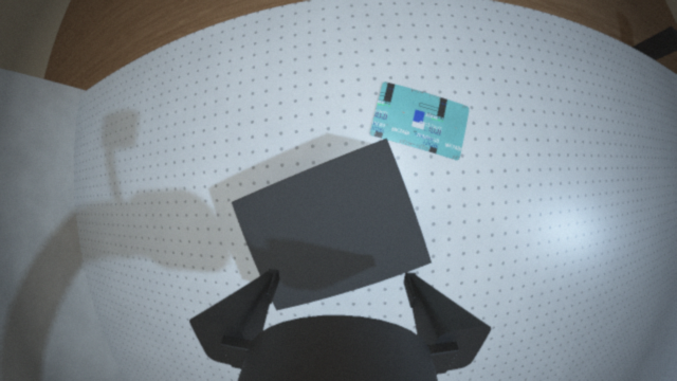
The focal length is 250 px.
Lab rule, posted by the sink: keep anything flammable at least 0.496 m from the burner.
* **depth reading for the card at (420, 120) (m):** 0.216
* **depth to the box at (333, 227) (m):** 0.187
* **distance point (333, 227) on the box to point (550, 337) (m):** 0.311
